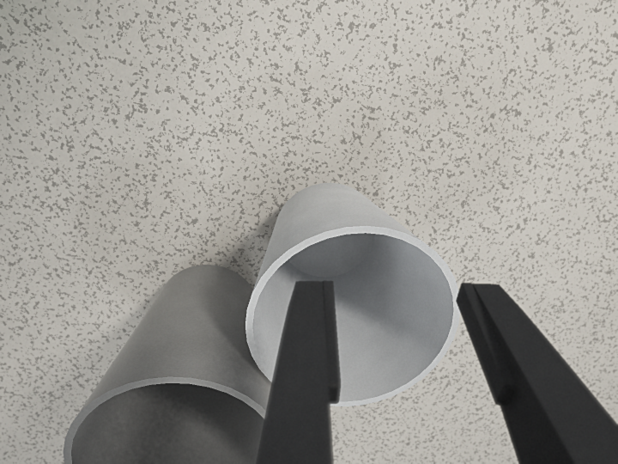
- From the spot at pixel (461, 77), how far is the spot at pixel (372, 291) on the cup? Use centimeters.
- about 12.7 centimeters
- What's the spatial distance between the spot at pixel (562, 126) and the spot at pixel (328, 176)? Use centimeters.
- about 13.9 centimeters
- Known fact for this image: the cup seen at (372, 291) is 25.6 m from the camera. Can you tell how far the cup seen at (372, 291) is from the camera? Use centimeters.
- I think there's been a mix-up: it looks like 25.6 centimeters, not 25.6 m.
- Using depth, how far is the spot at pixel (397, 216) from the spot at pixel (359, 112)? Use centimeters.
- about 6.8 centimeters
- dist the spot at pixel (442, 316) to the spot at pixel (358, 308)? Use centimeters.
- about 6.2 centimeters
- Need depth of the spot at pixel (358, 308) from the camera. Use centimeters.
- about 25.2 centimeters
